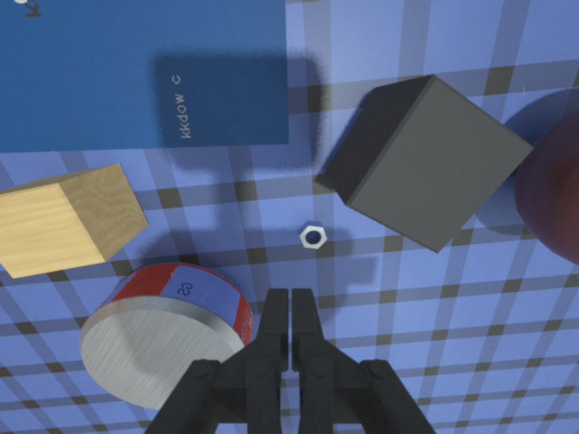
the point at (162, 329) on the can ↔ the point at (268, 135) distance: 10 centimetres
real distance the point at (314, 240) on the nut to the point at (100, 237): 10 centimetres
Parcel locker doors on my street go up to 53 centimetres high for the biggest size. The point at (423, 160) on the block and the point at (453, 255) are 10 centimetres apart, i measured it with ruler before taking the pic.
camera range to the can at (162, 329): 12 centimetres
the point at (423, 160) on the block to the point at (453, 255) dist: 10 centimetres
